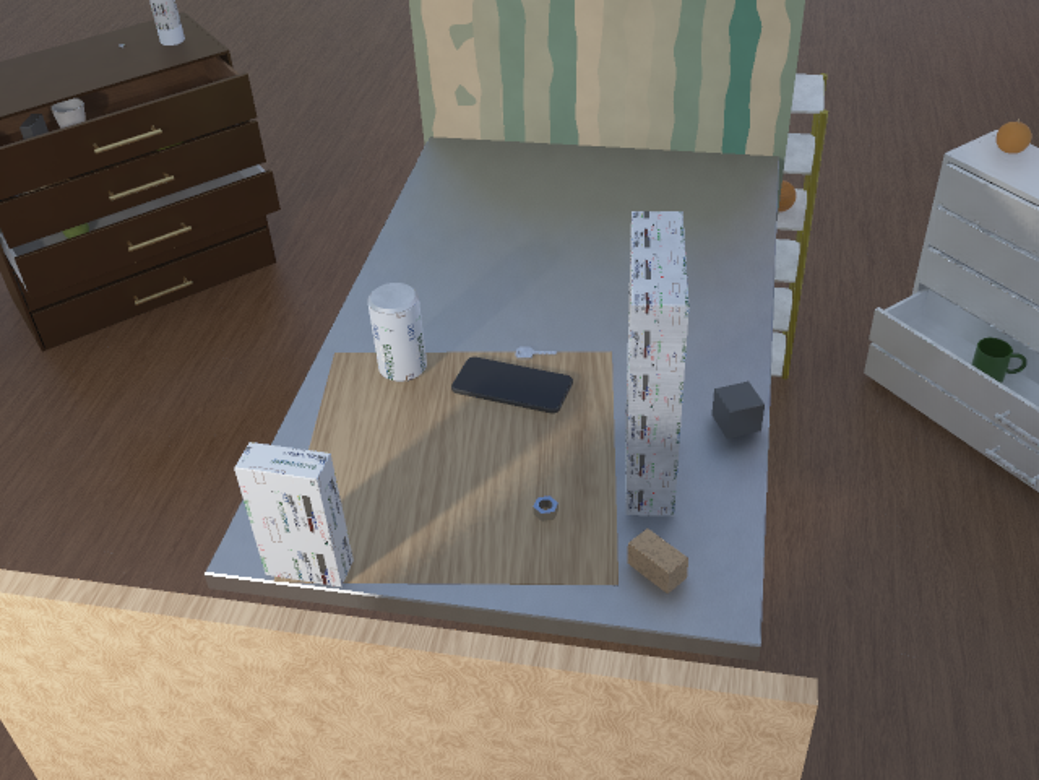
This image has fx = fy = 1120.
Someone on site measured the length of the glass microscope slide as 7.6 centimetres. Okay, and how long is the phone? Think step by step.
Distance ~ 147.7 cm
Edges: (459, 374), (565, 395)
Apparent size = sqrt((565 - 459)**2 + (395 - 374)**2) = 108 px
Actual size = distance * apparent size / focal length = 147.7 * 108 / 1120 = 14.2 cm
